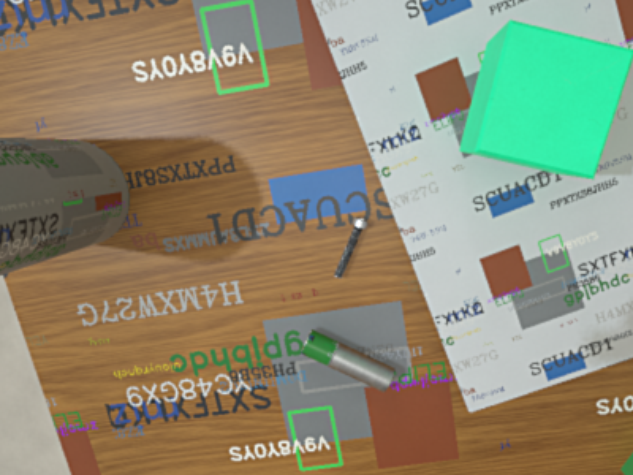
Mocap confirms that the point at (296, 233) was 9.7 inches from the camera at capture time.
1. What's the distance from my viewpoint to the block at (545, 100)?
6.3 inches
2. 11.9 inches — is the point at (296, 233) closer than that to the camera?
Yes
